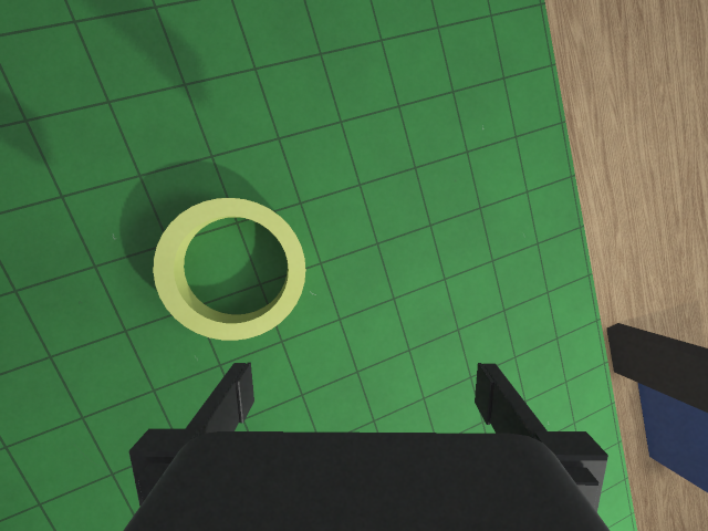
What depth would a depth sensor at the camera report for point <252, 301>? 0.256 m
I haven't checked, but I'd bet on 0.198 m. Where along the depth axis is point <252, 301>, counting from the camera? 0.256 m
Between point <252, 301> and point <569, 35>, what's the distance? 1.664 m
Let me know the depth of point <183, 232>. 0.217 m
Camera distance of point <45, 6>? 0.206 m
